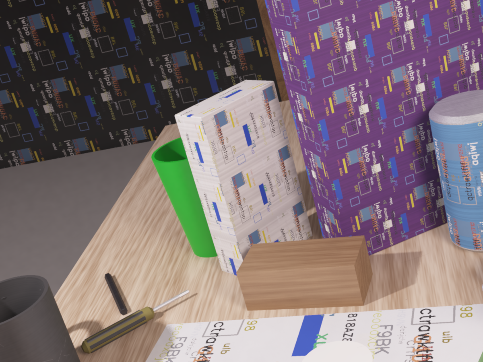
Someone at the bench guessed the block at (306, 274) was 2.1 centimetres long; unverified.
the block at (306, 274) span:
11.1 centimetres.
